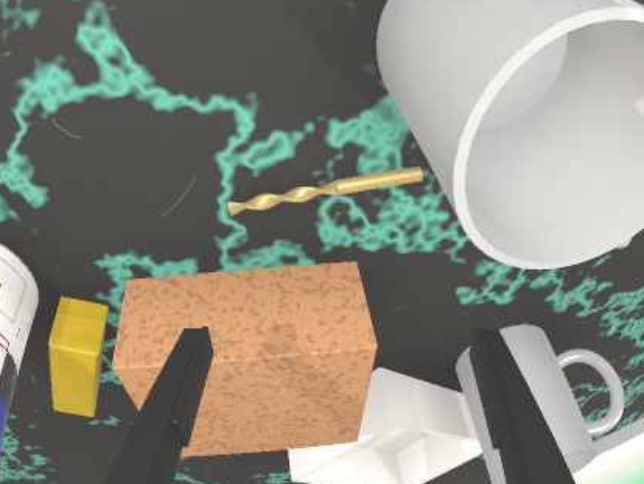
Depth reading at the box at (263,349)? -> The distance from the camera to the box at (263,349) is 20 centimetres.
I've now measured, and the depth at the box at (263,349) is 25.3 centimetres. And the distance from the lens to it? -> The box at (263,349) sits 25.3 centimetres from the camera.
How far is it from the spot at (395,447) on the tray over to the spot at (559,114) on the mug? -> Between the spot at (395,447) on the tray and the spot at (559,114) on the mug, the distance is 44.5 centimetres.
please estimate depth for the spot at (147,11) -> The distance between the lens and the spot at (147,11) is 18.3 centimetres.
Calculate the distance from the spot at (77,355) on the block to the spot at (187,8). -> The segment joining the spot at (77,355) on the block and the spot at (187,8) has a length of 21.6 centimetres.
